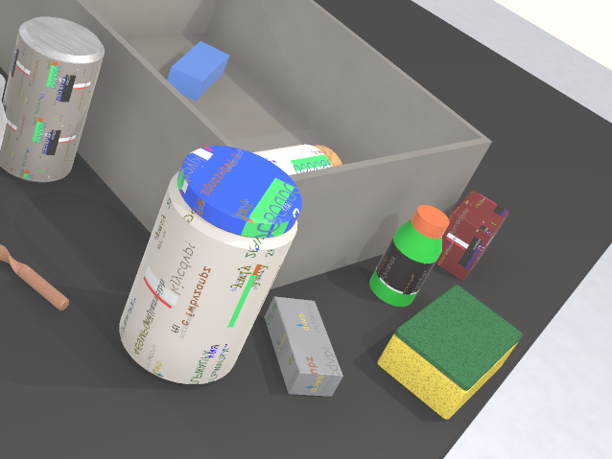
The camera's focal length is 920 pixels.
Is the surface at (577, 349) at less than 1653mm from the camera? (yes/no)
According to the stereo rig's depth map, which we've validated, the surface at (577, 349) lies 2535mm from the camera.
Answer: no
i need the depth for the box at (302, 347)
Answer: around 648mm
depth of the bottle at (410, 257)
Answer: around 744mm
